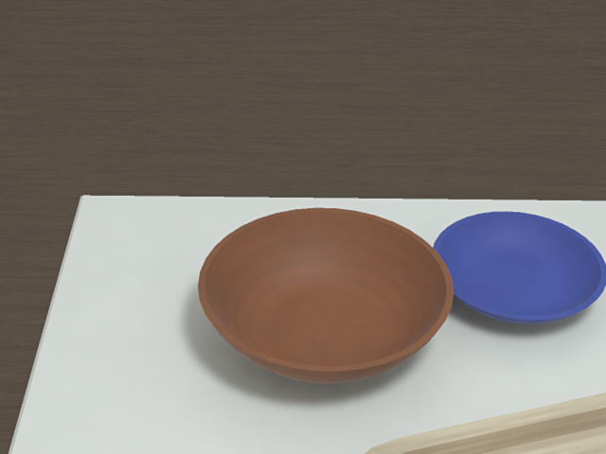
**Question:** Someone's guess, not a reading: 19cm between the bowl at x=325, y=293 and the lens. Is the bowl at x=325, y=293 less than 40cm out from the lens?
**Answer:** No

